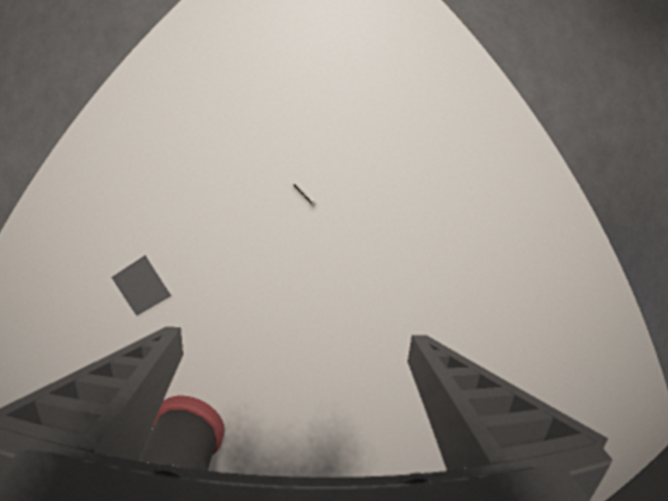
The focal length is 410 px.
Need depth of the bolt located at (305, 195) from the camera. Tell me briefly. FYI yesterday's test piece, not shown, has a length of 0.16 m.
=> About 0.377 m.
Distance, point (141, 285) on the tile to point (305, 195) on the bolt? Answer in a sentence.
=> I'd say 0.199 m.
